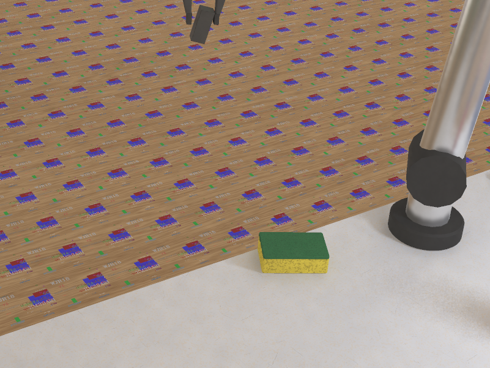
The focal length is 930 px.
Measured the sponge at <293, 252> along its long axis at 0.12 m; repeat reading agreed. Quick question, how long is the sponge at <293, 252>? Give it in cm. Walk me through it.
True size ≈ 12.0 cm (given)
So the length is 12.0 cm.
